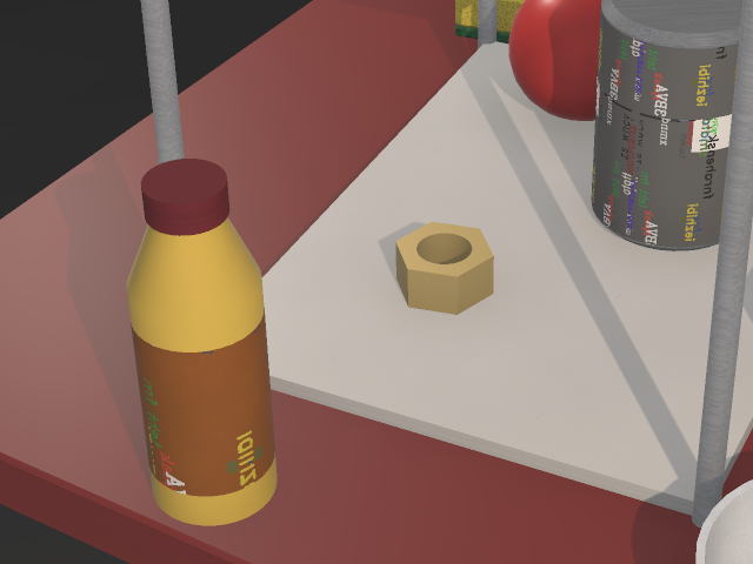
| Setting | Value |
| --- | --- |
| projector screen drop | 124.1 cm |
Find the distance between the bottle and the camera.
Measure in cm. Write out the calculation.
True size ≈ 4.8 cm
Edges: (134, 349), (266, 334)
Size in the image = √((266 - 134)² + (349 - 334)²) = 133 px
Focal length ≈ 1830 px
Distance = focal length · true size / size in the image = 1830 · 4.8 / 133 = 66.0 cm
